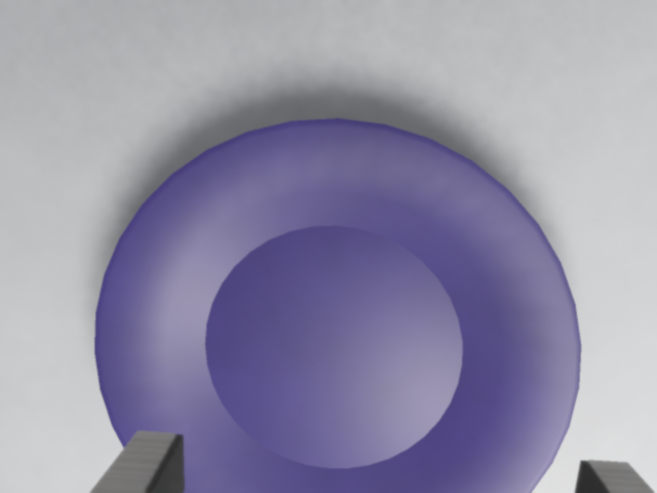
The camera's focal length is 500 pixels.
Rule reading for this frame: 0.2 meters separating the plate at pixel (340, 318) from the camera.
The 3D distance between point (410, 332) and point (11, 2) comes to 0.2 meters.
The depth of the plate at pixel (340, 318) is 0.2 meters.
